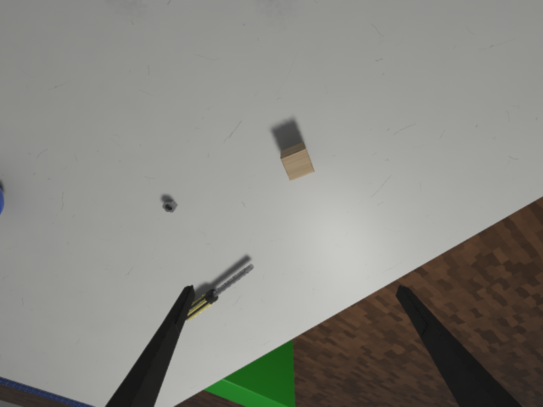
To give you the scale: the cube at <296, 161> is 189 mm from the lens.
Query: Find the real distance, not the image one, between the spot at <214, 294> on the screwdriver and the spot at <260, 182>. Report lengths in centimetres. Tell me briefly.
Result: 18.4cm
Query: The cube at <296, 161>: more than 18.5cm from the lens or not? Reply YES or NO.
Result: YES
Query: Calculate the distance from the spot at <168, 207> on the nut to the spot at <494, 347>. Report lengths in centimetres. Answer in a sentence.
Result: I get 240.7cm.
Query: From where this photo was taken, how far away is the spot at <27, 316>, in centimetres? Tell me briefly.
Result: 37.6cm from the camera.
